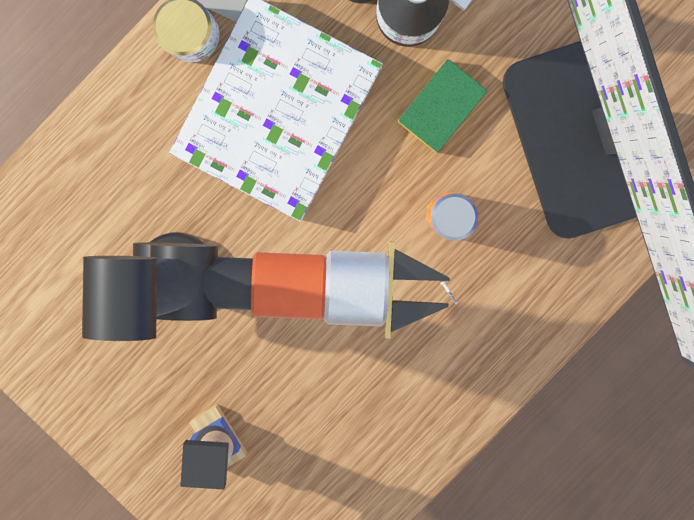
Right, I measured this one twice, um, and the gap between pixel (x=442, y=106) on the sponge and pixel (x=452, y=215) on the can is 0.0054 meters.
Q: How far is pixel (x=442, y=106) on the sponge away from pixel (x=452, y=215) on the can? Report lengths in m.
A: Roughly 0.16 meters. The 0.0054 meters figure must have the wrong number or unit.
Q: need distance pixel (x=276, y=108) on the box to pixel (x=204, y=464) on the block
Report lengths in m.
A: About 0.42 meters
